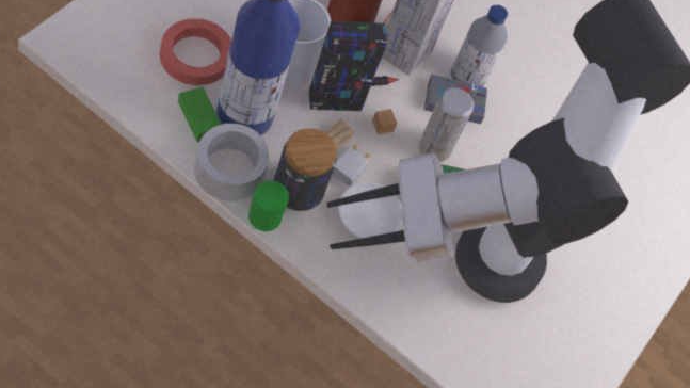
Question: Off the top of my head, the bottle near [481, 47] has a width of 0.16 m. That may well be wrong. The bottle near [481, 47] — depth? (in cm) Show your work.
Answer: Real size ≈ 5.8 cm
Edge pixels: (466, 37), (500, 52)
Size in pixels = sqrt((500 - 466)^2 + (52 - 37)^2) = 37 px
Focal length ≈ 1250 px
Depth = focal length * real size / size in pixels = 1250 * 5.8 / 37 = 195.9 cm
